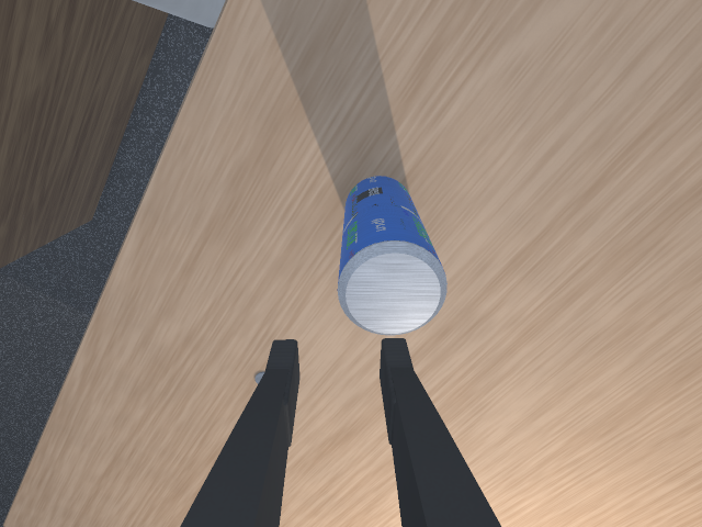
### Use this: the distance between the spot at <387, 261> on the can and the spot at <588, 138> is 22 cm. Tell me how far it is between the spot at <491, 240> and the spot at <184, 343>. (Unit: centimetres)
32 cm

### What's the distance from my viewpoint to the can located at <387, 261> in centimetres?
It's 17.4 cm away.

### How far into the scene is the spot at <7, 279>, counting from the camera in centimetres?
It's 124.7 cm away.

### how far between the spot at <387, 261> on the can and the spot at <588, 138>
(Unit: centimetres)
Straight line: 22 cm.

